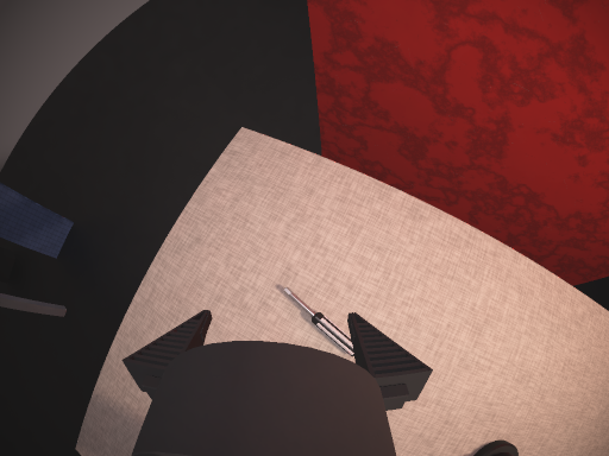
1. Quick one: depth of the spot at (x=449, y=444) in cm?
26 centimeters
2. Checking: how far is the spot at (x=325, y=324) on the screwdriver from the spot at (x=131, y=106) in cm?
236 centimeters
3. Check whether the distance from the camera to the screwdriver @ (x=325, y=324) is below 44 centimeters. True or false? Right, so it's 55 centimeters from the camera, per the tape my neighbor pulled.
false
